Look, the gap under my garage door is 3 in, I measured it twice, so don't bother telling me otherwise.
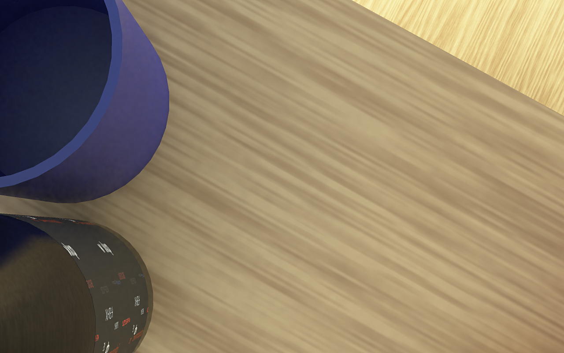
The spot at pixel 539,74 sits 35 in from the camera.
